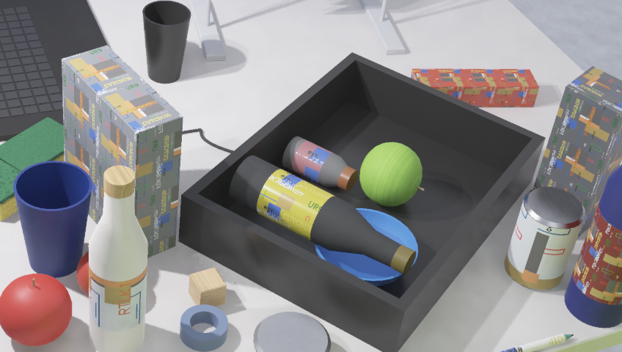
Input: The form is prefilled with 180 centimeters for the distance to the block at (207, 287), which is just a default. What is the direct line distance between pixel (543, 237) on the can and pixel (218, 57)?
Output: 59 centimeters
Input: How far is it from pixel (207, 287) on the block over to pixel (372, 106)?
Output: 46 centimeters
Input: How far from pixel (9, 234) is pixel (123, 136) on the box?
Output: 22 centimeters
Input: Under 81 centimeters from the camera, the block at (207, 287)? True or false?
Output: False
